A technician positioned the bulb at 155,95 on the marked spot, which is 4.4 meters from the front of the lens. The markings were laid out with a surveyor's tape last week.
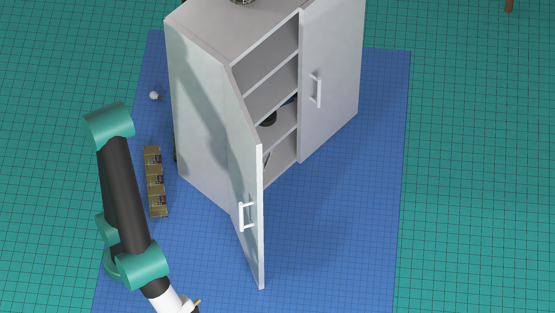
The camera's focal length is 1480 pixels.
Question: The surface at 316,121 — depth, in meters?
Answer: 4.19 metres.

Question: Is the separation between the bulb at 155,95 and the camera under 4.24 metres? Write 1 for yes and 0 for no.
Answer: 0

